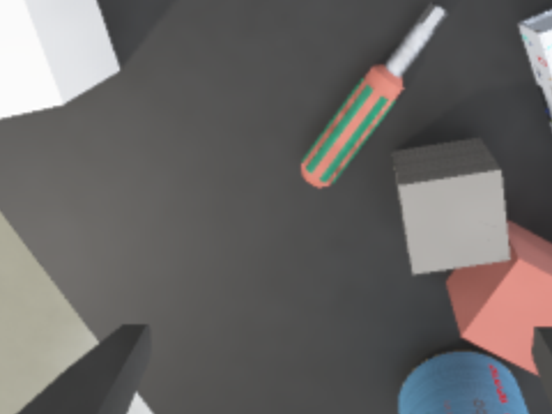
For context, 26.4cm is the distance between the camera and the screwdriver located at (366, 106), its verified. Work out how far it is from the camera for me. 26.4cm
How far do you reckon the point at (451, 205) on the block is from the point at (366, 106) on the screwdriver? 5.7cm
